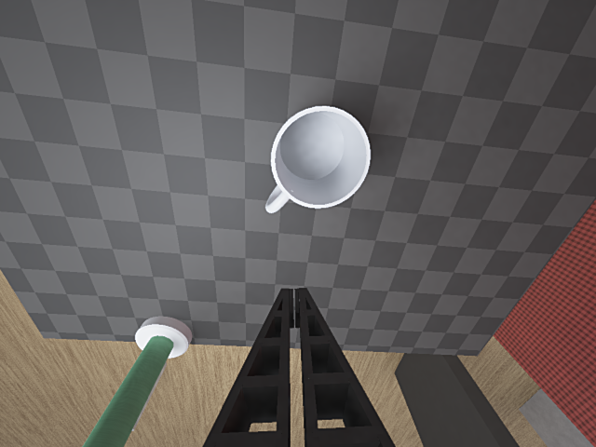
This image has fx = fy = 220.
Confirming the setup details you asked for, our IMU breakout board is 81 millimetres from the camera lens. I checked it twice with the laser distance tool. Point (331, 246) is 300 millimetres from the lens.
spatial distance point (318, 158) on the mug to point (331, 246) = 121 millimetres
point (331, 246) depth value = 300 millimetres
